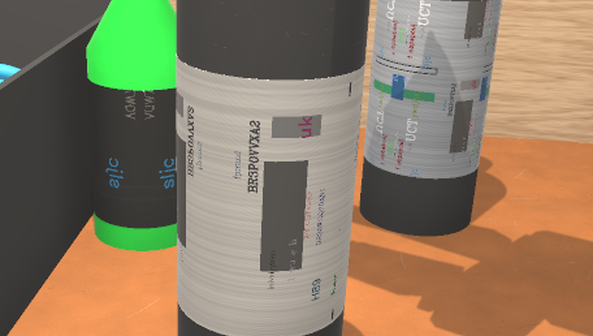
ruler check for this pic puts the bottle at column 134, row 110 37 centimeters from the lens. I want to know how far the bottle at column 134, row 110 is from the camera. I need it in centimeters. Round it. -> 37 centimeters
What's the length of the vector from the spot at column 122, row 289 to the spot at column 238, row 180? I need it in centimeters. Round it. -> approx. 13 centimeters
